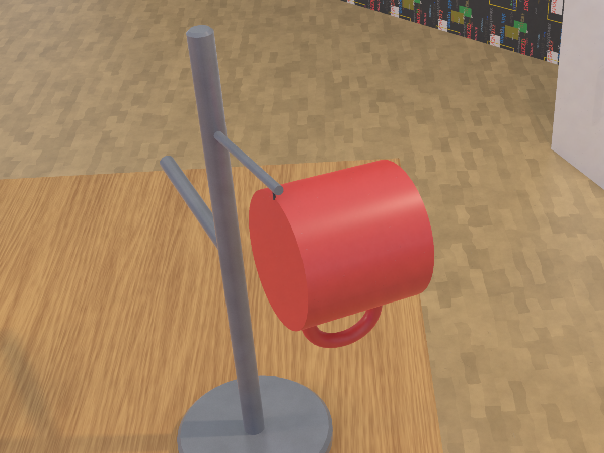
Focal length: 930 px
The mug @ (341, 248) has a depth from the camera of 20.4in.
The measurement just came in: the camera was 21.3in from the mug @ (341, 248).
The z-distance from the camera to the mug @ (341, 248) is 21.3in.
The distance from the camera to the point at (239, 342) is 28.3in.
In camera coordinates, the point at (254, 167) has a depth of 22.2in.
